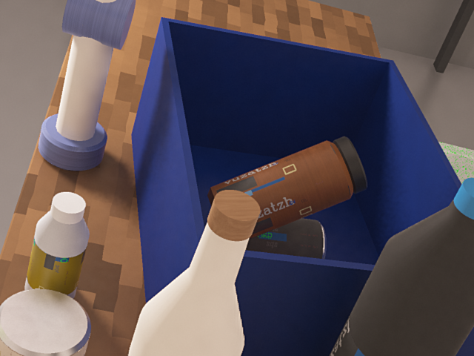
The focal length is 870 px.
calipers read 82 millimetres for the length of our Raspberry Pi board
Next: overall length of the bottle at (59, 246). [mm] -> 96 millimetres
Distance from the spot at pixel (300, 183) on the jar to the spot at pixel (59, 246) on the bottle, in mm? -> 237 millimetres
